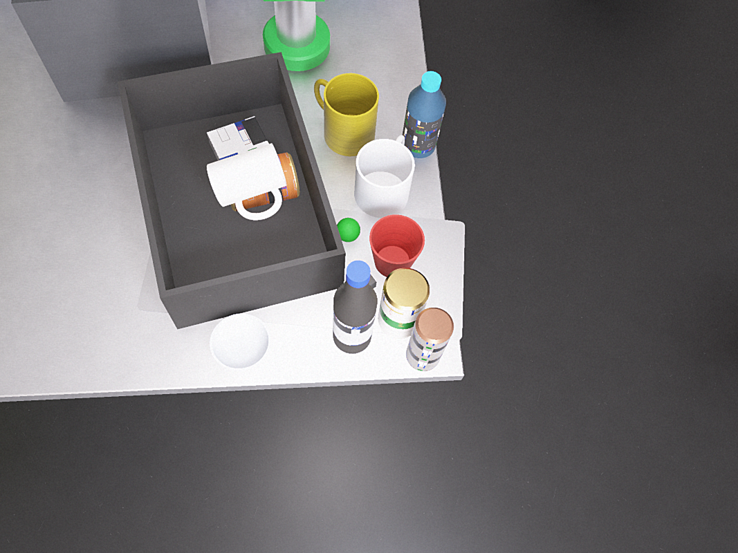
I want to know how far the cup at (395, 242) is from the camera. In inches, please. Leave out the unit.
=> 43.9
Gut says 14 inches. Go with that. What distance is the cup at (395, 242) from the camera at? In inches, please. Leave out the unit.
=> 43.9
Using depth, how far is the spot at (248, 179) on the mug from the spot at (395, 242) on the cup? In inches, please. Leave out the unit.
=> 10.1
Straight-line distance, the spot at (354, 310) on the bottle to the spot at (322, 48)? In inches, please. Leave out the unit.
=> 22.7
